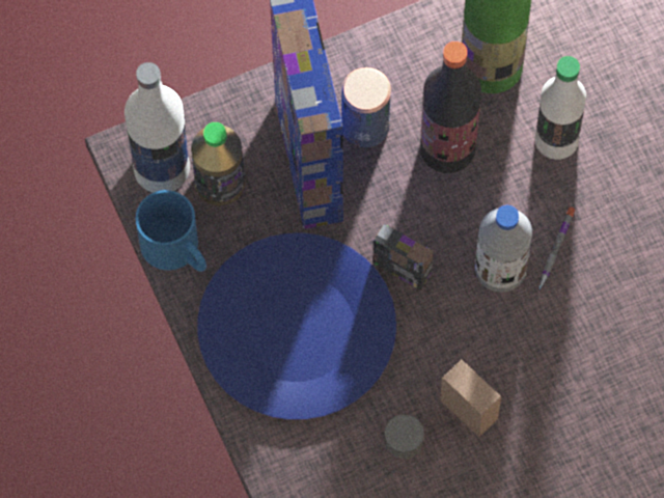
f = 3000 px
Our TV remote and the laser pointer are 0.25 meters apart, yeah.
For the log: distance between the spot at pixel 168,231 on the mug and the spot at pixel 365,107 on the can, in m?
The distance is about 0.32 meters.
